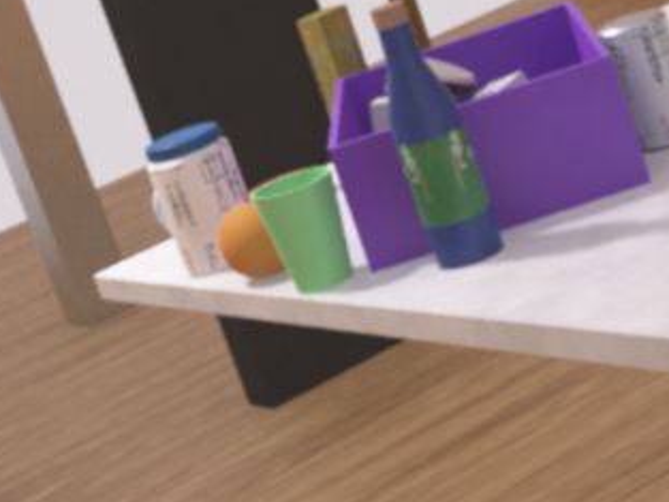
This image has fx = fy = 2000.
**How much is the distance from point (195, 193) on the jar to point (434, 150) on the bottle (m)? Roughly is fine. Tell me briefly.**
approx 0.4 m

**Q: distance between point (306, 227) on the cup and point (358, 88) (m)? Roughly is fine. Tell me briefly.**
Just about 0.4 m.

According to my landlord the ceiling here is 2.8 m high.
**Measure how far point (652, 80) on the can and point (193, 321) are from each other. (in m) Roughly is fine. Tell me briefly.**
roughly 2.8 m

